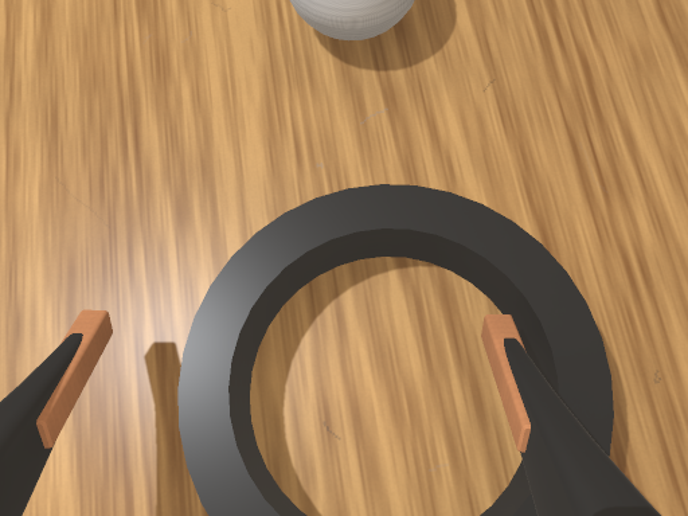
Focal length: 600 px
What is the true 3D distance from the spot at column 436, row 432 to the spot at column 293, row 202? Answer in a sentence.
Measured point to point, the spot at column 436, row 432 and the spot at column 293, row 202 are 7.7cm apart.
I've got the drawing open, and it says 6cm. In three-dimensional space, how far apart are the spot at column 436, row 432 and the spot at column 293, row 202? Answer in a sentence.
As the crow flies, the spot at column 436, row 432 to the spot at column 293, row 202 is 6cm.
